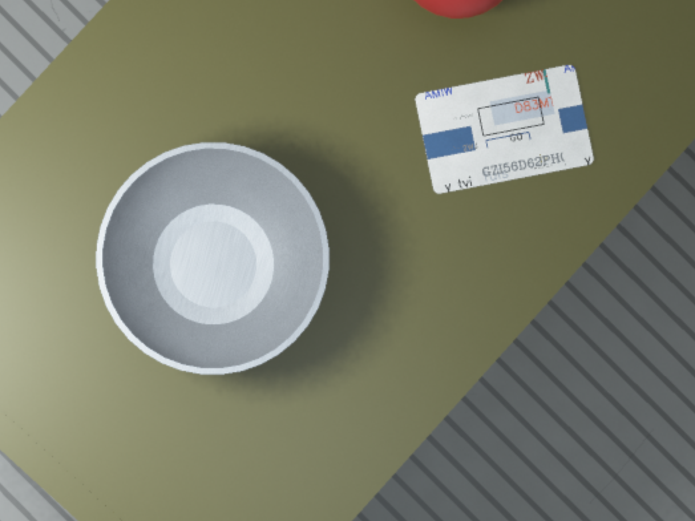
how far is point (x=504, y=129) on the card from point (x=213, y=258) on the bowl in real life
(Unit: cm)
From point (x=213, y=258) on the bowl to point (x=504, y=129) on the card it is 16.8 cm.
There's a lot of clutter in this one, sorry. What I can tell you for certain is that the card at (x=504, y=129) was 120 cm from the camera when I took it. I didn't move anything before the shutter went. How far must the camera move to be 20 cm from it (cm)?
That comes to 100 cm.
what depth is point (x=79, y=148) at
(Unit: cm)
The camera depth at point (x=79, y=148) is 118.9 cm.
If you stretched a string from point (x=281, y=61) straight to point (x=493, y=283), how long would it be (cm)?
In the real scene, point (x=281, y=61) and point (x=493, y=283) are separated by 16 cm, point to point.
